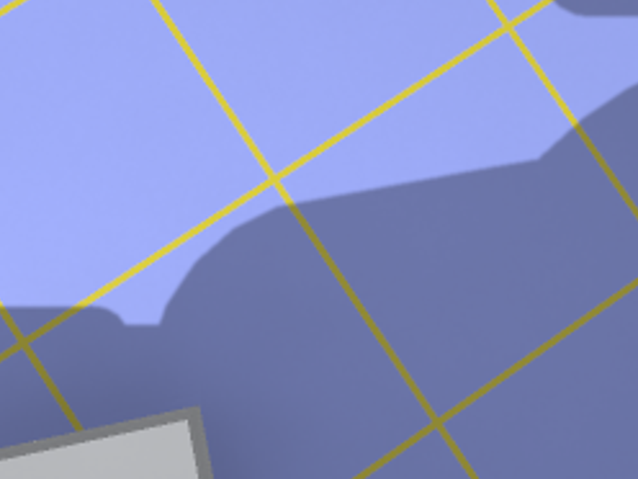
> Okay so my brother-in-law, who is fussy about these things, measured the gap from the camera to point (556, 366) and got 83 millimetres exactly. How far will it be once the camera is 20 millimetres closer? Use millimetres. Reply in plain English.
That would be 63 millimetres.
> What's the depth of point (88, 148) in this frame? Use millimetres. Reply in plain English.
It's 83 millimetres away.
